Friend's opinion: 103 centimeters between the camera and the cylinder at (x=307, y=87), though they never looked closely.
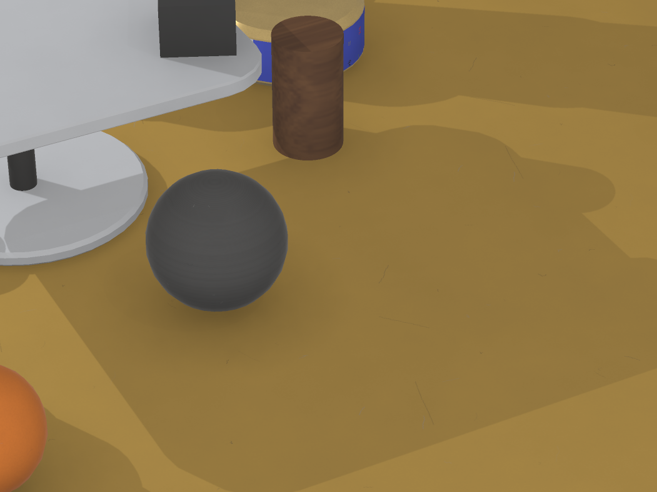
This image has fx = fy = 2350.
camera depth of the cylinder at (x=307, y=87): 119 centimeters
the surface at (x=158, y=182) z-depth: 120 centimeters
